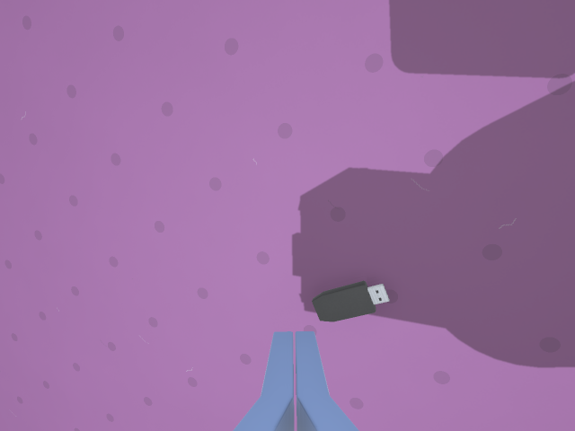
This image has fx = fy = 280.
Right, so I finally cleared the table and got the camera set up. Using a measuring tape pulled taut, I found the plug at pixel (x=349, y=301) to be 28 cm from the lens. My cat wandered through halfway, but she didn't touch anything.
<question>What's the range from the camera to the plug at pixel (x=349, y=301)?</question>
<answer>28 cm</answer>
